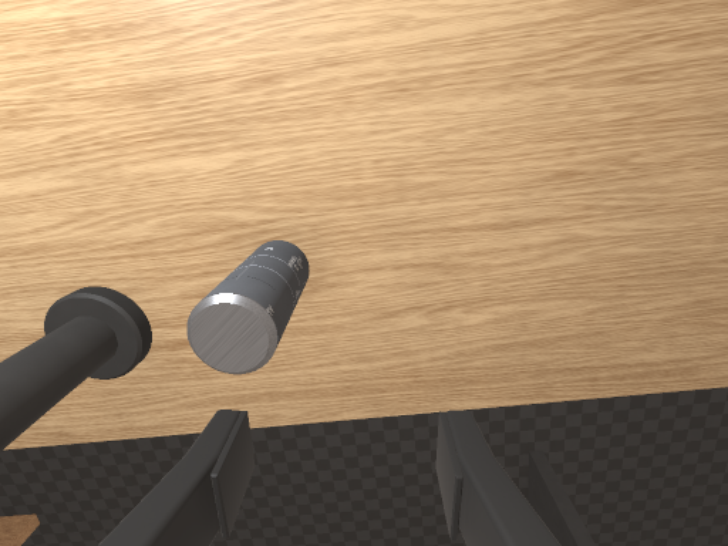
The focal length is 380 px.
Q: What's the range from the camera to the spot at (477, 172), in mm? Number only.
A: 316
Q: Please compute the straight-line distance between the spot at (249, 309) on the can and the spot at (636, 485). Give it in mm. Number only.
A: 1924
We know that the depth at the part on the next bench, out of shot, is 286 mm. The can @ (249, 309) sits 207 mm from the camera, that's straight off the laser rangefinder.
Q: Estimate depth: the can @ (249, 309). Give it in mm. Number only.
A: 207
